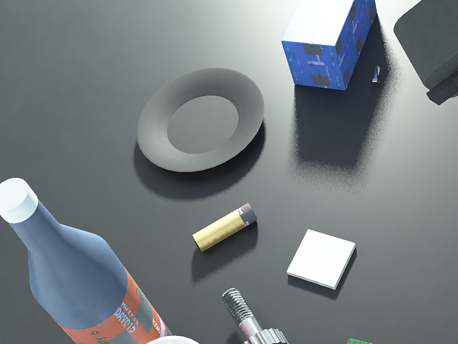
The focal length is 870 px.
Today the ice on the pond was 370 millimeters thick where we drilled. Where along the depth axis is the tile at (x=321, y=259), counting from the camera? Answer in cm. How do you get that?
True size ≈ 5.5 cm
Endpoints: (297, 250), (345, 266)
Apparent size = √((345 − 297)² + (266 − 250)²) = 51 px
Depth = focal length × true size / apparent size = 870 × 5.5 / 51 = 93.8 cm
